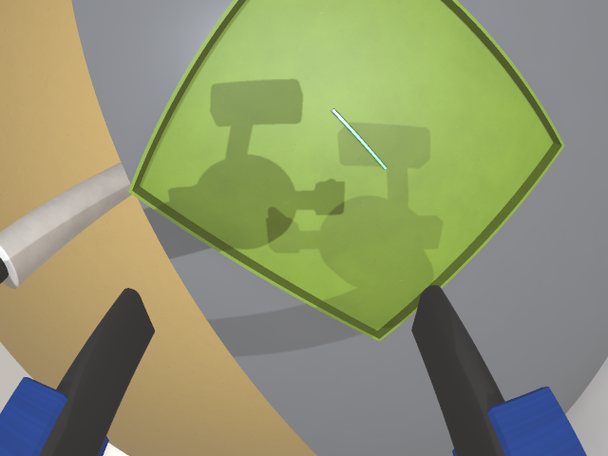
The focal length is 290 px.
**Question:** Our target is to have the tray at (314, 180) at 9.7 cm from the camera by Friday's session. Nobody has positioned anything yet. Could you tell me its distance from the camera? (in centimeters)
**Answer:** ~22.2 cm

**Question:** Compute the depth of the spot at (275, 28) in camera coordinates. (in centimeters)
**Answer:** ~17 cm

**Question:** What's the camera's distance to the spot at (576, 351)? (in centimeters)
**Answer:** ~36 cm

